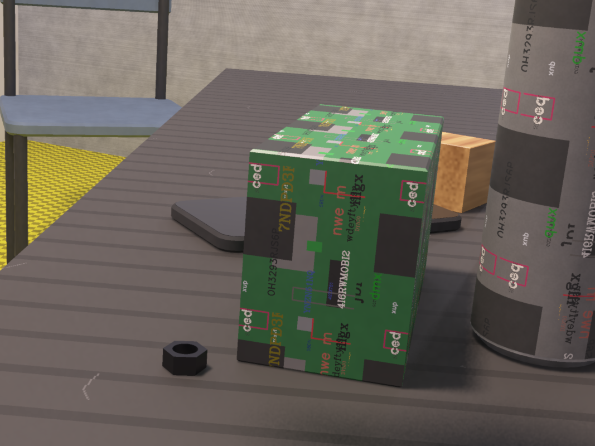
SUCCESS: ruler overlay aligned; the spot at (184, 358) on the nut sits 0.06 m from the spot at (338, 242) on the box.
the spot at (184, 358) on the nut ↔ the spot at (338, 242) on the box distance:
0.06 m
